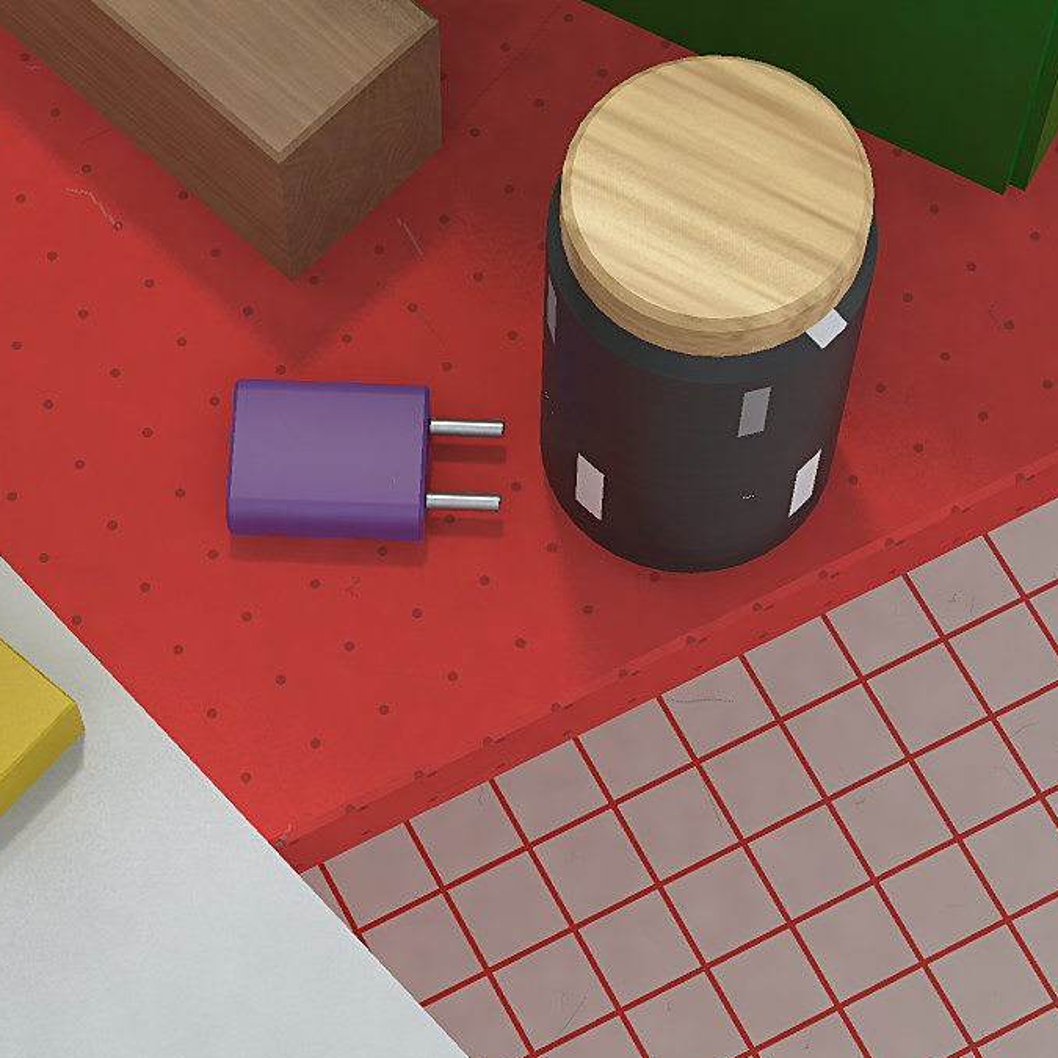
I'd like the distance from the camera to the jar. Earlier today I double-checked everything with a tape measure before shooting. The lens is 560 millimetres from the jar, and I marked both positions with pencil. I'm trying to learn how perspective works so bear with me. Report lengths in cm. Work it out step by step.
Distance from the camera = 56.0 cm, as given
Answer: 56.0 cm
